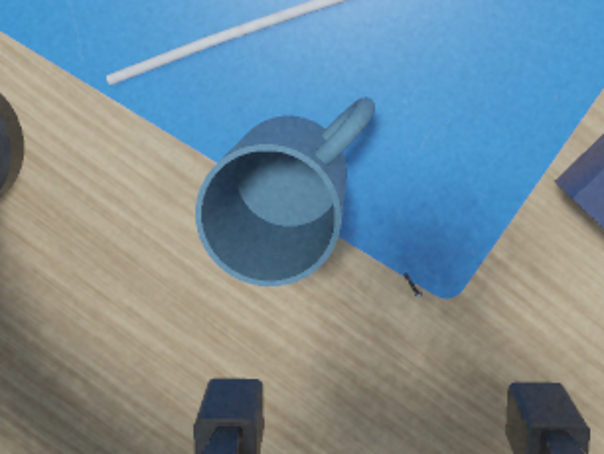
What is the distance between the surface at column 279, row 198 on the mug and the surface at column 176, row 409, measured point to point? The vector from the surface at column 279, row 198 on the mug to the surface at column 176, row 409 has a length of 0.165 m.
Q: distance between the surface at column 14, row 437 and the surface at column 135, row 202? The straight-line distance between the surface at column 14, row 437 and the surface at column 135, row 202 is 0.191 m.
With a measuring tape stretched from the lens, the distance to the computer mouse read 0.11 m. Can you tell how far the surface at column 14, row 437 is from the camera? The surface at column 14, row 437 has a depth from the camera of 0.566 m.
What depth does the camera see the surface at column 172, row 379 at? Seen from the camera, the surface at column 172, row 379 lies at a depth of 0.546 m.
